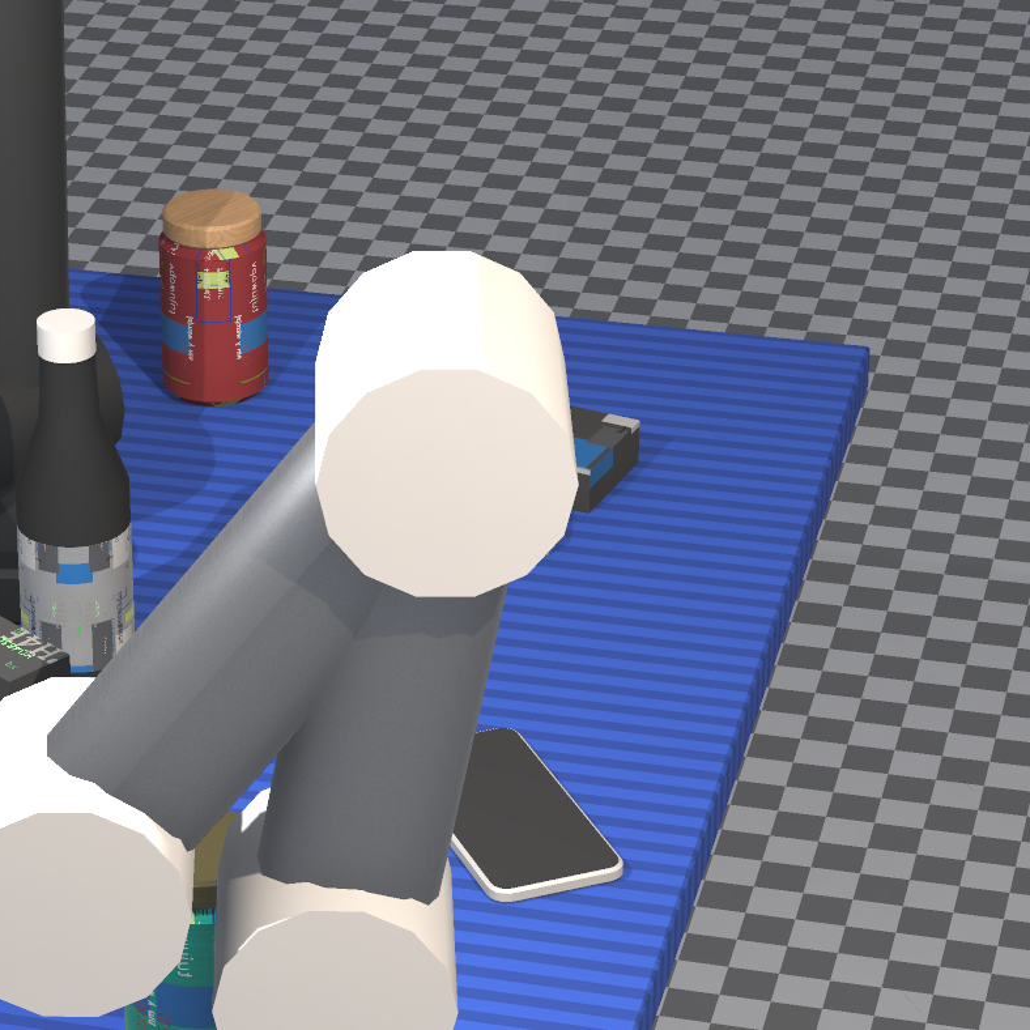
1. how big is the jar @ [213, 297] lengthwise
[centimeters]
13 centimeters
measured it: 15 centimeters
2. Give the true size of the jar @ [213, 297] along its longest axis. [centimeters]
15 centimeters
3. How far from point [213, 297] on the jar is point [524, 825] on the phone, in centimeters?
60 centimeters
